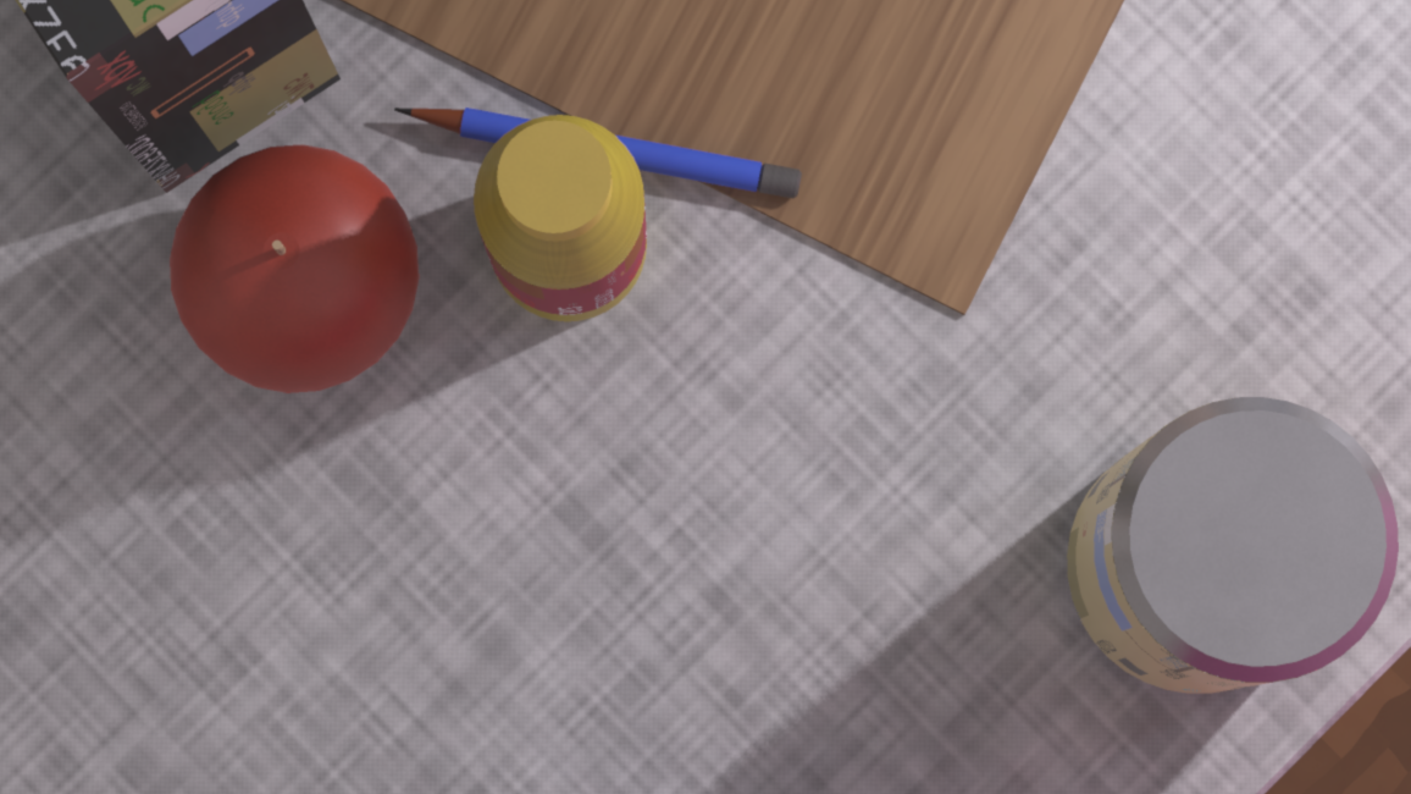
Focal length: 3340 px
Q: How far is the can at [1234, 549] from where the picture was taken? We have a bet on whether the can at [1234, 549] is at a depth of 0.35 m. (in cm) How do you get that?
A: Real span ≈ 7.3 cm
Endpoints: (1205, 404), (1256, 684)
Span in pixels = √((1256 − 1205)² + (684 − 404)²) = 285 px
Depth = focal length × real span / span in pixels = 3340 × 7.3 / 285 = 85.6 cm
